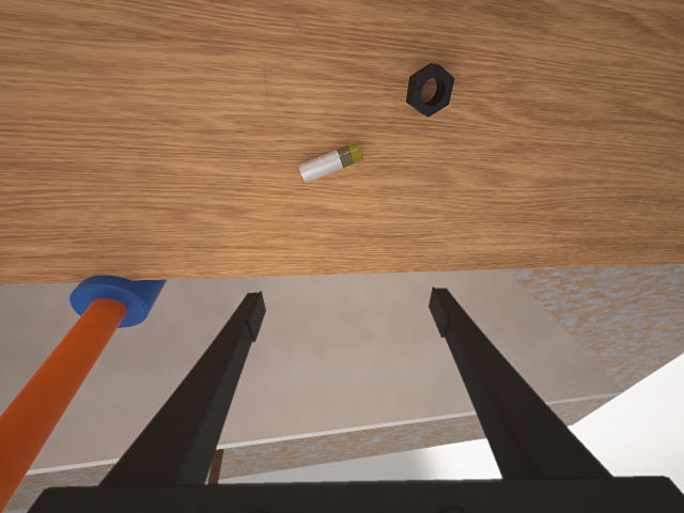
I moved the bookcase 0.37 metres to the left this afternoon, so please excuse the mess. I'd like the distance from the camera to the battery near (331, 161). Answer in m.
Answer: 0.284
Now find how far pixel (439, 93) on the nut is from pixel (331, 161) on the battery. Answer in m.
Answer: 0.129
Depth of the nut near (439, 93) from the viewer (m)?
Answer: 0.268
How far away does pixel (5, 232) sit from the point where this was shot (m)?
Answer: 0.299
